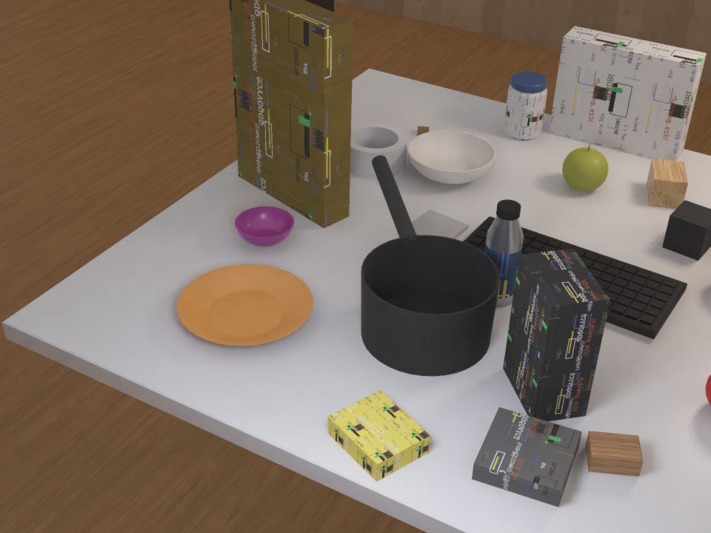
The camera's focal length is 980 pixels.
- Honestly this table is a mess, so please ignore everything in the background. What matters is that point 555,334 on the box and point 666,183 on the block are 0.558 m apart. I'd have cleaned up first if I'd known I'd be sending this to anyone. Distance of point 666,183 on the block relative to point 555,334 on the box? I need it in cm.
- 55.8 centimeters
